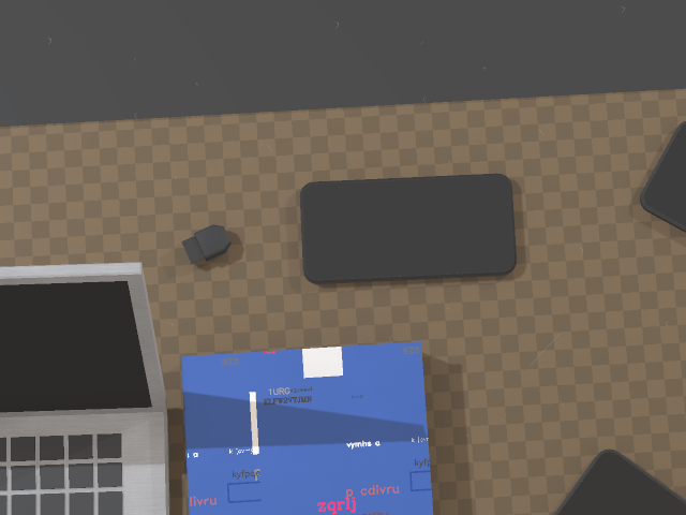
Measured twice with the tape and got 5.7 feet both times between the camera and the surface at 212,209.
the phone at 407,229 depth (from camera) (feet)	5.7
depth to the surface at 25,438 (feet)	5.5
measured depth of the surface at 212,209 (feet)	5.7
